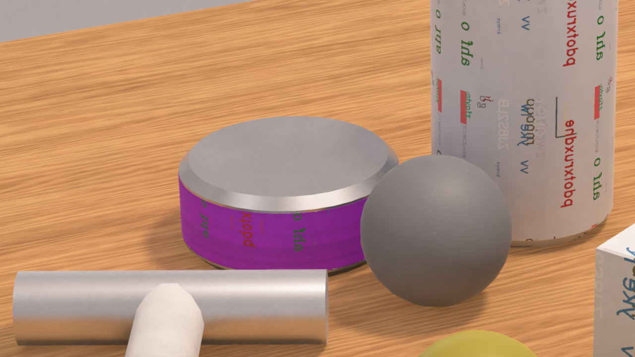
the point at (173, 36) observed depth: 43.5 inches
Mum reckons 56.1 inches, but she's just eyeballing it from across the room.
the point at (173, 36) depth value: 43.5 inches
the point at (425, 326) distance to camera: 32.7 inches
